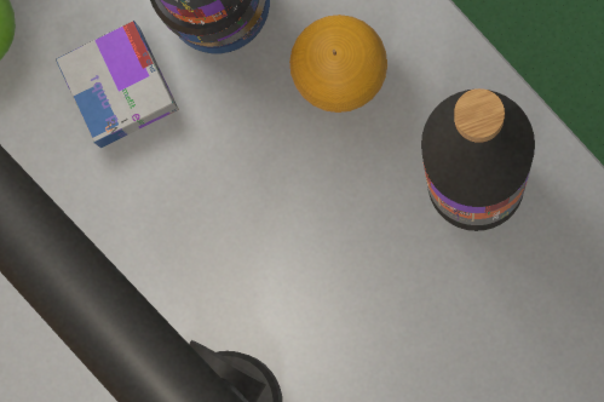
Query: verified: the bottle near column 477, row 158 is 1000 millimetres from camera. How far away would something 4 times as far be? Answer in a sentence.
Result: Going by the figure you gave, it's 4000 millimetres.
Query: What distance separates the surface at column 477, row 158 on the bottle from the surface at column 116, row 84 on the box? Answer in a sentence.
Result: Taking depth into account, the surface at column 477, row 158 on the bottle and the surface at column 116, row 84 on the box are 356 millimetres apart.
